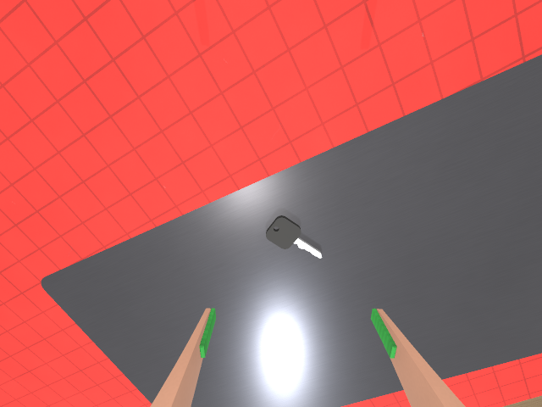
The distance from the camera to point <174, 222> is 17 cm.
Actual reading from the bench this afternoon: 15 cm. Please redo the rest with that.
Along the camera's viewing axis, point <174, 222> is 15 cm out.
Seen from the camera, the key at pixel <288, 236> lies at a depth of 15 cm.
